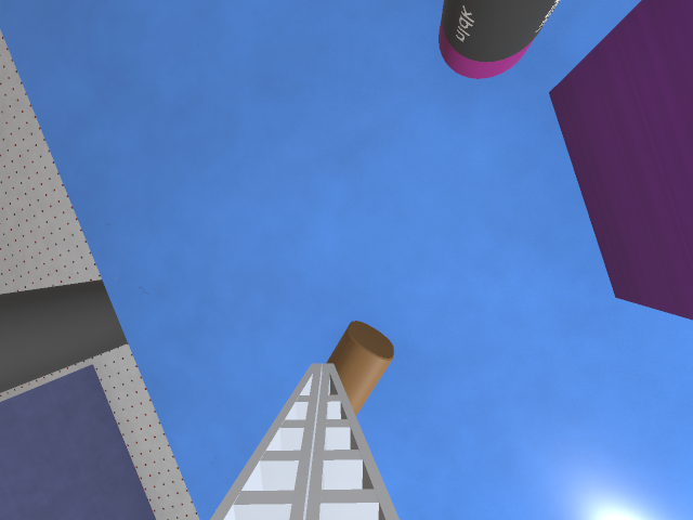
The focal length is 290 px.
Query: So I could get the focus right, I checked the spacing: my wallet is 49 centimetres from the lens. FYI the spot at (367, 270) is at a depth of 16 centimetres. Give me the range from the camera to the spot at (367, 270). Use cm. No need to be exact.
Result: From what you told me, 16 centimetres.
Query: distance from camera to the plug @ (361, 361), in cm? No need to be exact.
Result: It's 13 centimetres away.
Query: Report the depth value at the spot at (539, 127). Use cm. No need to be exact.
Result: 14 centimetres.
